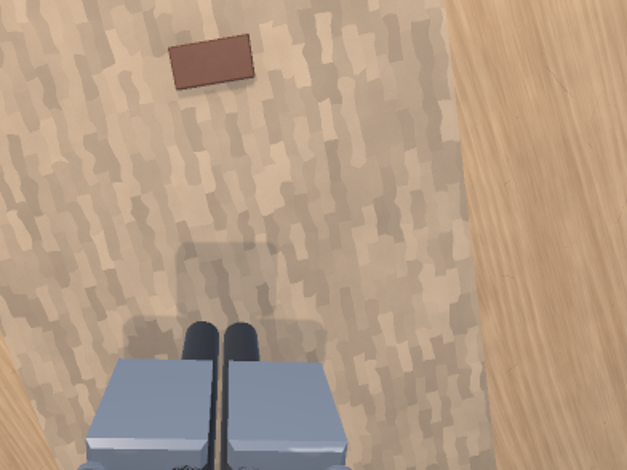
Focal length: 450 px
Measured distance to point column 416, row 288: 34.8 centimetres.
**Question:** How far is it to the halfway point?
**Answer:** 17.4 centimetres.

